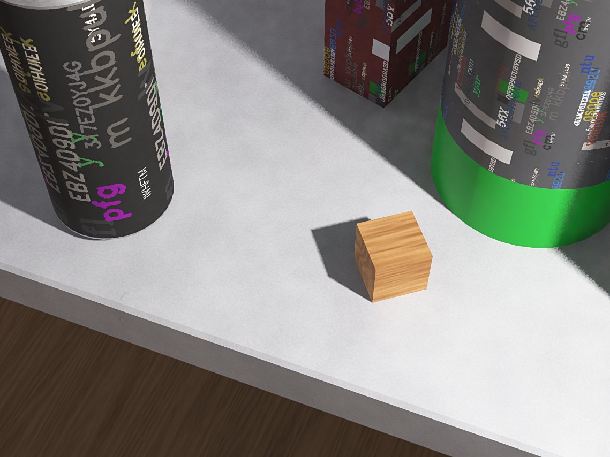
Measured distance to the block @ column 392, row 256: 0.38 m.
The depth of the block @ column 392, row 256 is 0.38 m.
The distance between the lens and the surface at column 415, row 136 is 0.45 m.
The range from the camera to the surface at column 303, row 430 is 1.052 m.
